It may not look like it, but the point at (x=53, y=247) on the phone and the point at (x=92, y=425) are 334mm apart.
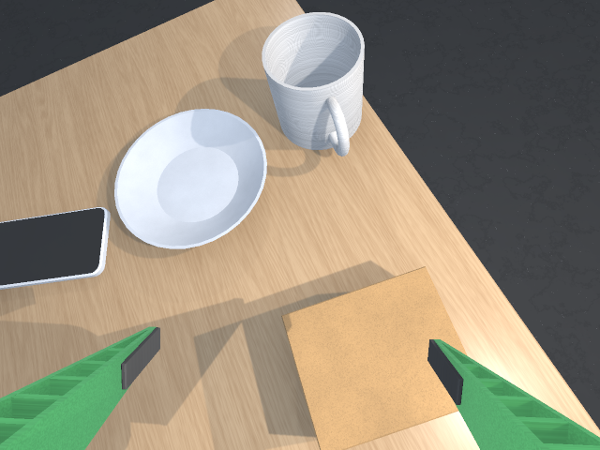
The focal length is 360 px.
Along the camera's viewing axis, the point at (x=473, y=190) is 1207mm out.
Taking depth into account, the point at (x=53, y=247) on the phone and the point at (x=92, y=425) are 334mm apart.
